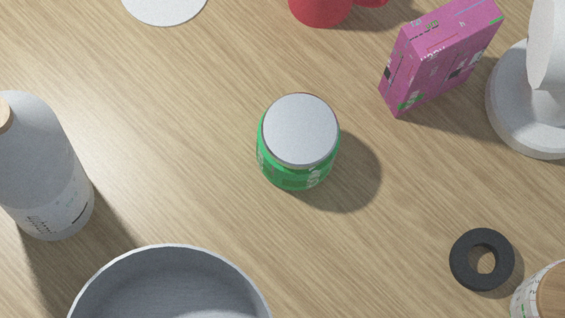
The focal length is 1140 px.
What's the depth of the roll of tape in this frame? About 1160mm
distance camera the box About 1037mm
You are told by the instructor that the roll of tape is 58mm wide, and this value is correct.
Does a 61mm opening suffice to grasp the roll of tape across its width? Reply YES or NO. YES
